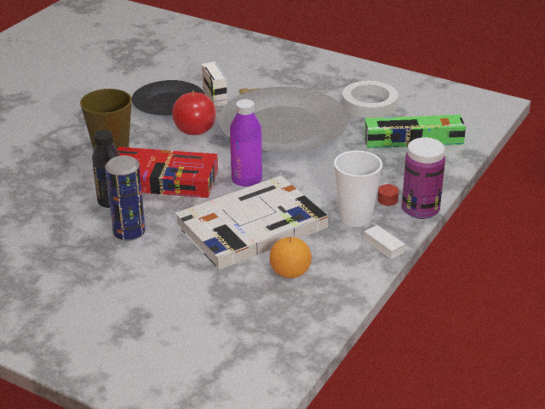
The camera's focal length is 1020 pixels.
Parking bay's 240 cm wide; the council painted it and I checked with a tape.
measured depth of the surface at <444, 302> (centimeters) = 287
